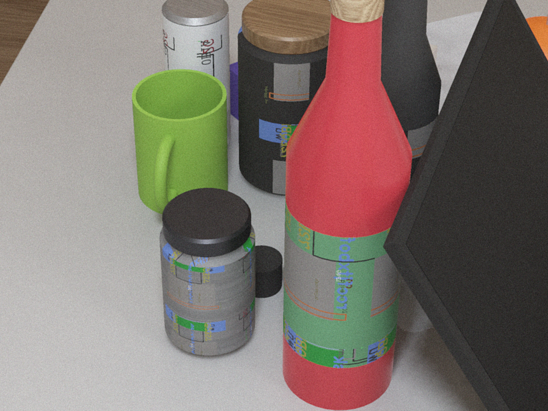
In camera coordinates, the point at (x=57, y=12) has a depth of 1.285 meters.
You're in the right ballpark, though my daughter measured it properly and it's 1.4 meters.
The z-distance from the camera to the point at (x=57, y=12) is 1.4 meters.
